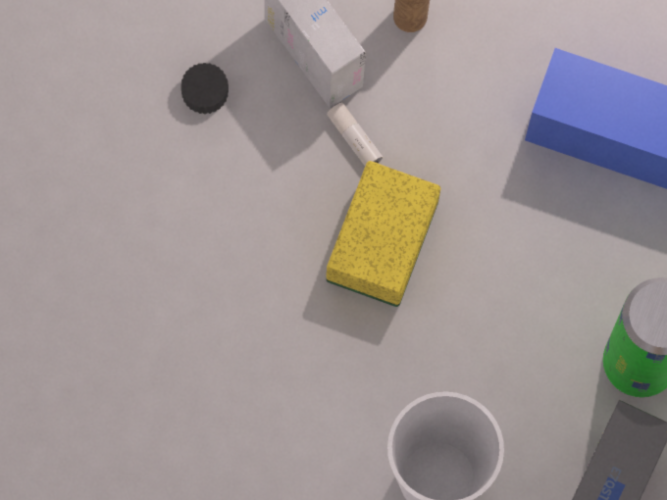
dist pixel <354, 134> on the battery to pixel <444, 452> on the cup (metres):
0.24
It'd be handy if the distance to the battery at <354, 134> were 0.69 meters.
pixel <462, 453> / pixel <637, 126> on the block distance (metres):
0.26
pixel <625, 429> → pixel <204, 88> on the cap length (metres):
0.4
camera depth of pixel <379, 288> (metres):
2.13
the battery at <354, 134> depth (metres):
2.18
